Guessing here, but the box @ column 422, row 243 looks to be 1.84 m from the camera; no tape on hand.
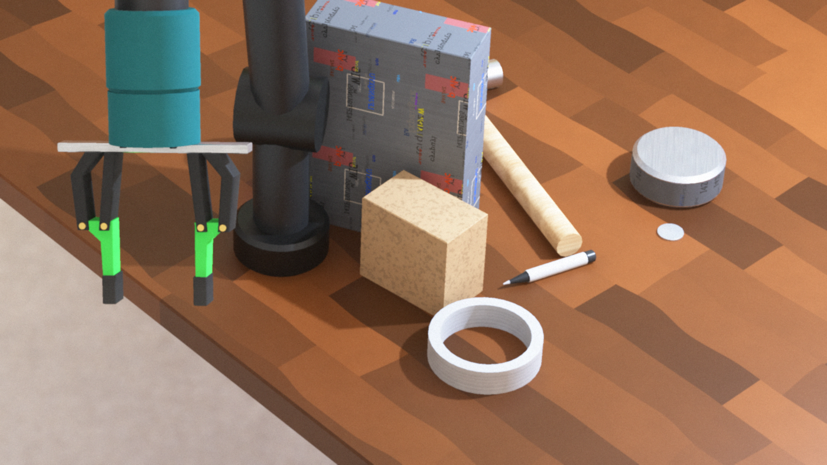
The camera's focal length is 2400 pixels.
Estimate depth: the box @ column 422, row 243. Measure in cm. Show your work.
Actual size: about 11.7 cm
Opposite edges: (362, 212), (483, 276)
Size in the image = sqrt((483 - 362)^2 + (276 - 212)^2) = 137 px
Distance = focal length * actual size / size in the image = 2400 * 11.7 / 137 = 205.0 cm
